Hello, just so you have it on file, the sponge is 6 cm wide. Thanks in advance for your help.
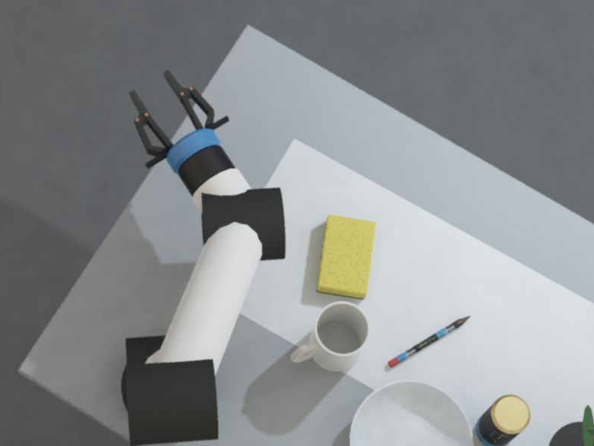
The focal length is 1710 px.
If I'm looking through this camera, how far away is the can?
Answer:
about 192 cm
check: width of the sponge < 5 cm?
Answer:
nope
